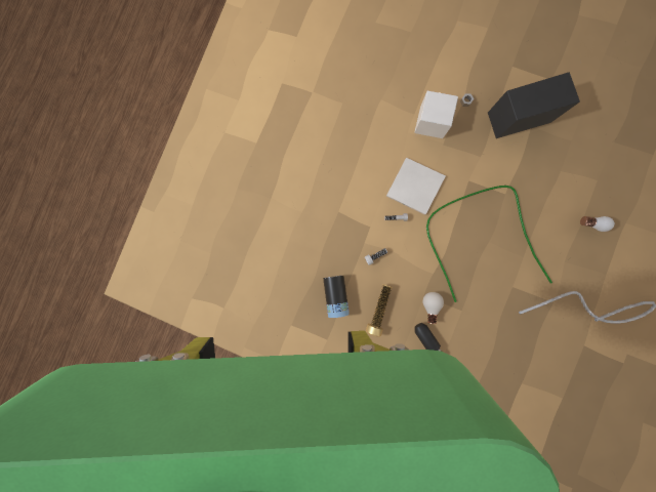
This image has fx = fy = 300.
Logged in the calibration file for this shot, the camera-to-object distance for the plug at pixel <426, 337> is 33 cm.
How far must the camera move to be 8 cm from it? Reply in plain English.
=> That would be 25 cm.
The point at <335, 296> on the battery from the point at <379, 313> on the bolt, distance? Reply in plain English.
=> As the crow flies, the point at <335, 296> on the battery to the point at <379, 313> on the bolt is 5.5 cm.
